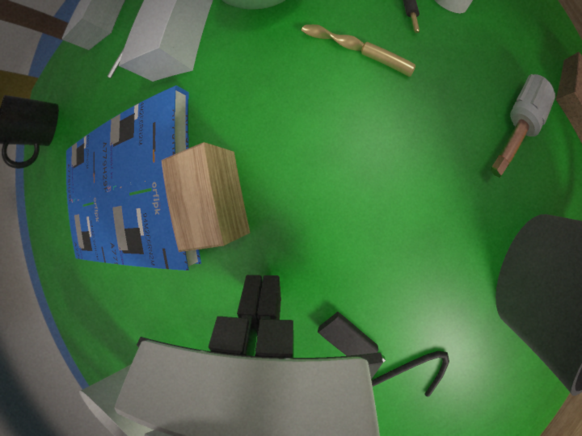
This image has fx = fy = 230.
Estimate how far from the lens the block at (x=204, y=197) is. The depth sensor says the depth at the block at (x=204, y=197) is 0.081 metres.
0.081 metres

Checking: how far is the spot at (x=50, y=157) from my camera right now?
0.157 metres

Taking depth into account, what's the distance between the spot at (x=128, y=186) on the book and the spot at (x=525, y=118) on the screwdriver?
0.213 metres

